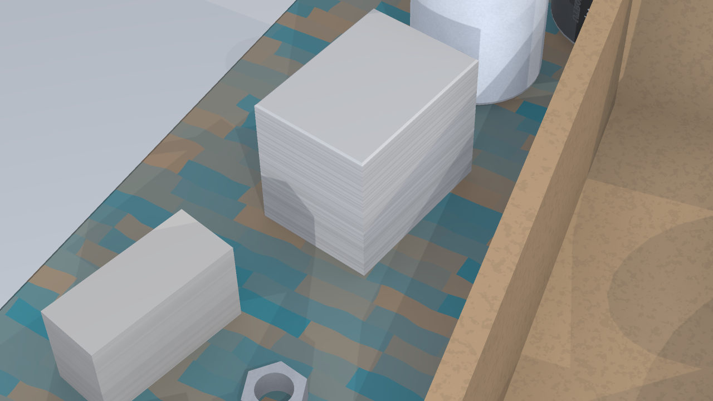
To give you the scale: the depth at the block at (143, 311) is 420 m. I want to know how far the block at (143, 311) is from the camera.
Roughly 420mm. The 420 m figure must have the wrong number or unit.
